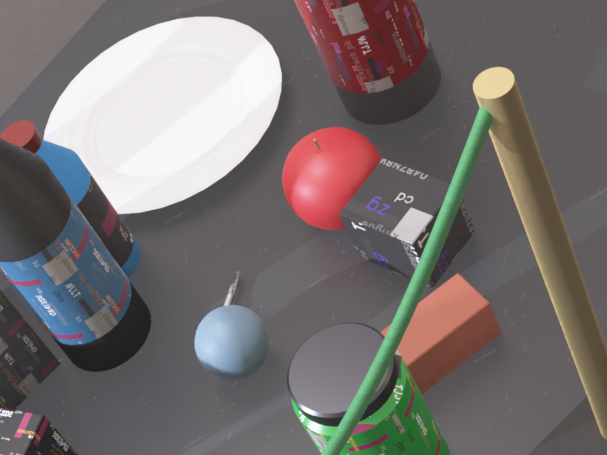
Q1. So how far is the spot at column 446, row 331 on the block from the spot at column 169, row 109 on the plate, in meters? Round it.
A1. About 0.41 m, straight-line.

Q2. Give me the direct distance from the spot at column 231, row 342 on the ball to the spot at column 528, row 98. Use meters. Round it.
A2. About 0.32 m apart.

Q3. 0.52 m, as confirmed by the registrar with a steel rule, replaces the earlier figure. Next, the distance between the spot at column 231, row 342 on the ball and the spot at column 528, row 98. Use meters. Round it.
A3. It's 0.52 m.

